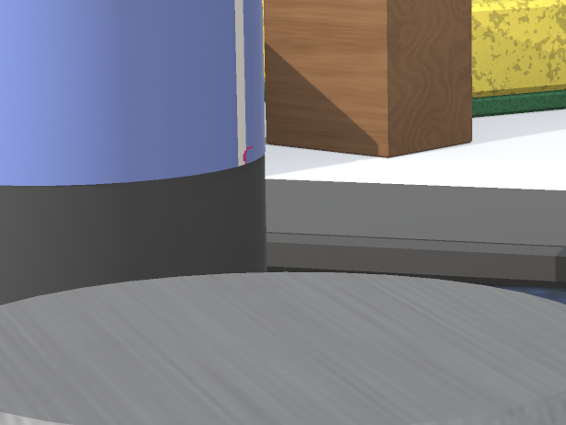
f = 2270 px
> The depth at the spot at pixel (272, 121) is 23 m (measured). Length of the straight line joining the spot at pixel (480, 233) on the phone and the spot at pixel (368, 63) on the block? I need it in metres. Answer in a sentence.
I get 0.164 m.
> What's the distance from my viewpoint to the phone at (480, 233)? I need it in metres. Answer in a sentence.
The depth is 0.457 m.
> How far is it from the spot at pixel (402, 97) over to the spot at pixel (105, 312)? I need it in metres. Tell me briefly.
Approximately 0.356 m.
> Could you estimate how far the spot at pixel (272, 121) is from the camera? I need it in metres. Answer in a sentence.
I think there's been a mix-up: it looks like 0.642 m, not 23 m.
